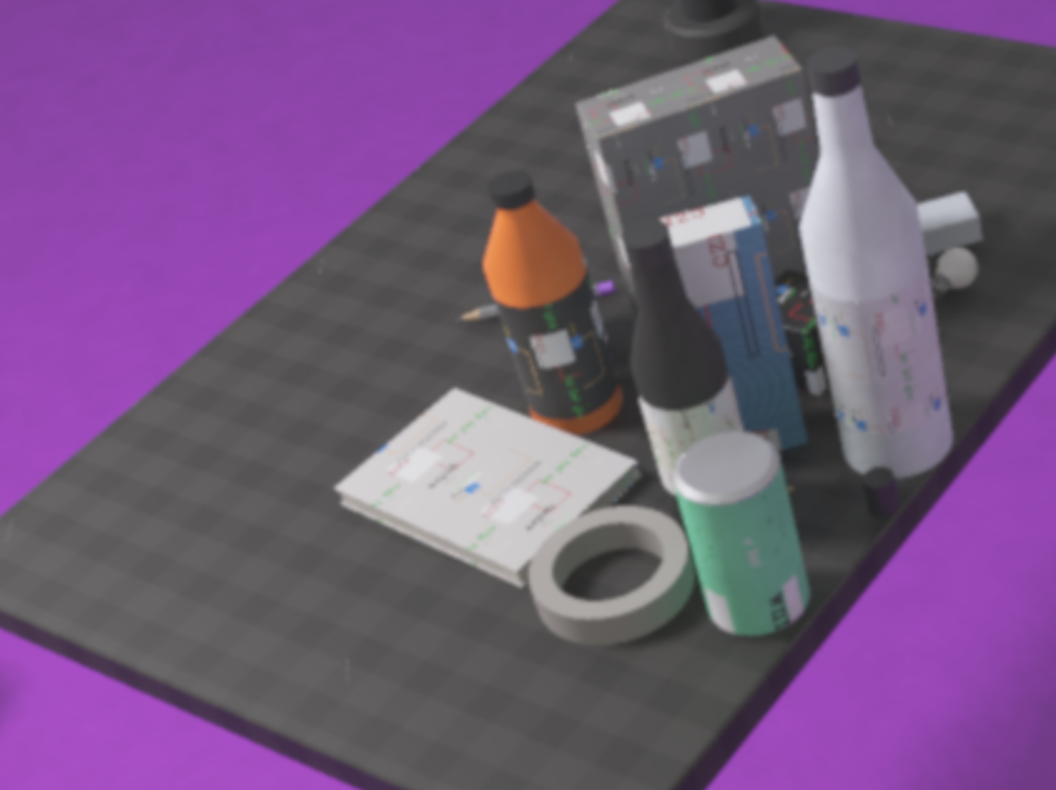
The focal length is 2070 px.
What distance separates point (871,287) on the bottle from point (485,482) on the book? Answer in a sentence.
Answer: The straight-line distance between point (871,287) on the bottle and point (485,482) on the book is 0.3 m.
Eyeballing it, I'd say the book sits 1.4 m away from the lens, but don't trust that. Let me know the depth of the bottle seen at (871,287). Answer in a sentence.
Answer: The camera sees the bottle seen at (871,287) at a depth of 1.3 m.
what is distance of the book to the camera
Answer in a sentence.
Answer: Measured from the camera, the book is 1.5 m away.
